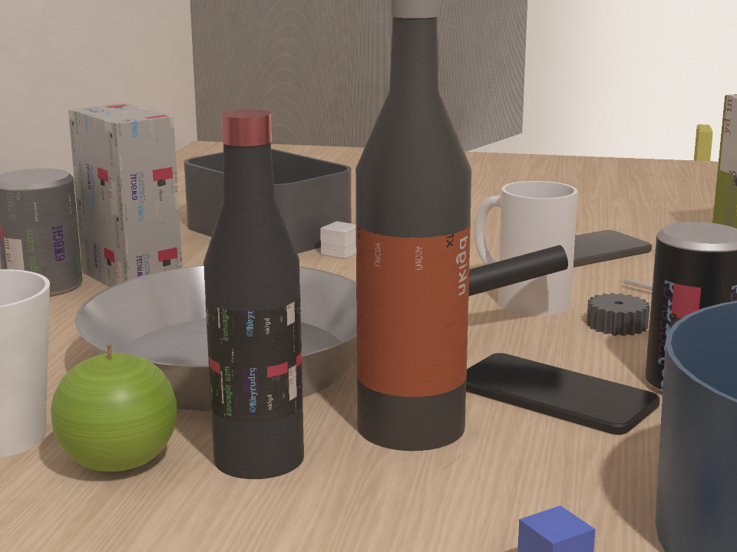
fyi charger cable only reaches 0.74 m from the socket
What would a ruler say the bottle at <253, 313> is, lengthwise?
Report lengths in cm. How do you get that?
Distance from the camera ~ 69.3 cm
Edge pixels: (244, 110), (260, 478)
Span in pixels = sqrt((260 - 244)**2 + (478 - 110)**2) = 368 px
Focal length ~ 1120 px
Real span = distance from the camera * span in pixels / focal length = 69.3 * 368 / 1120 = 22.8 cm
